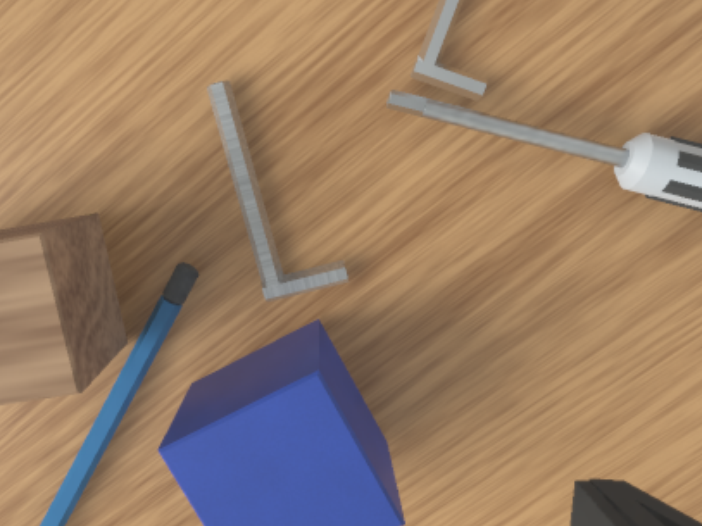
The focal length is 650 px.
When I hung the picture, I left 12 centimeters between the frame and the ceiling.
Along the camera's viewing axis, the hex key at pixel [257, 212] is 19 centimeters out.
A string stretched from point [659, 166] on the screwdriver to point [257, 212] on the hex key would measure 11 centimeters.
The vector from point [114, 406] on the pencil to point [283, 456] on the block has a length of 7 centimeters.
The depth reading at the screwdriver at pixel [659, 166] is 18 centimeters.
